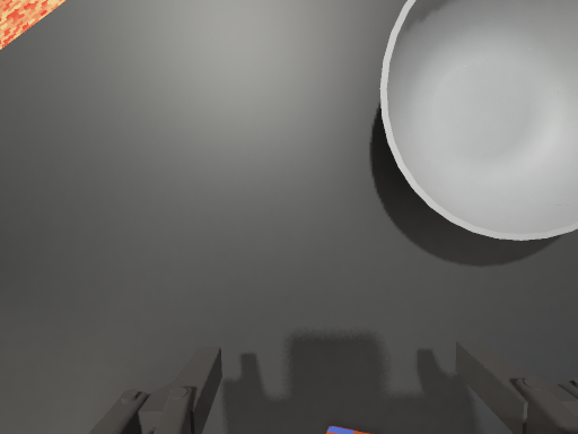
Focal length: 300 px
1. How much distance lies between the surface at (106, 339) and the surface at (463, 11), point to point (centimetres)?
About 27.1 cm, straight-line.
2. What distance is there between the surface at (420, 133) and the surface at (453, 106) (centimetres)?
About 2.4 cm, straight-line.
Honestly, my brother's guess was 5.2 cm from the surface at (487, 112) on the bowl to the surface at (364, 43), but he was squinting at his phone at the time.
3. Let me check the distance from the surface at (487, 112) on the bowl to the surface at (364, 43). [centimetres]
Around 8 cm.
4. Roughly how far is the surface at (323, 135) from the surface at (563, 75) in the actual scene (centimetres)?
About 13.4 cm apart.
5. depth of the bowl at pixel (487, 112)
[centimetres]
About 16.8 cm.
